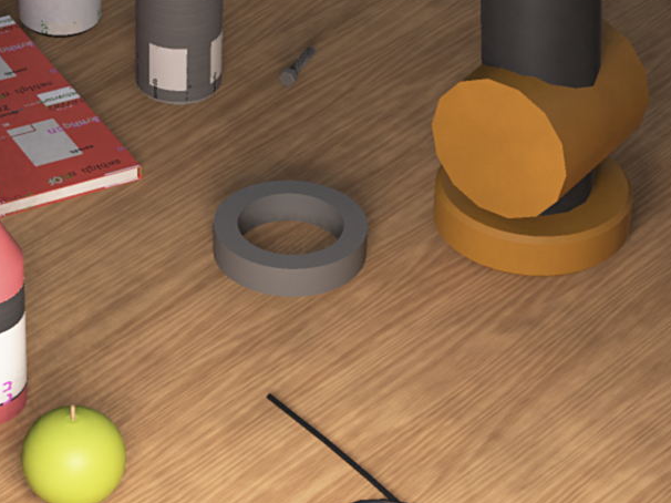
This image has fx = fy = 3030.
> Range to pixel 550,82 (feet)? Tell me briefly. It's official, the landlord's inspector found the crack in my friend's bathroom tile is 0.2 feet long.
6.9 feet.
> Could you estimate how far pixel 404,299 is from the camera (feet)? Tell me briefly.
7 feet.
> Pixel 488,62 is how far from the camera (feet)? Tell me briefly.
Pixel 488,62 sits about 6.9 feet away.
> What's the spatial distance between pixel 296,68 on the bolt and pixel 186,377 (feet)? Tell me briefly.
Around 1.3 feet, point to point.
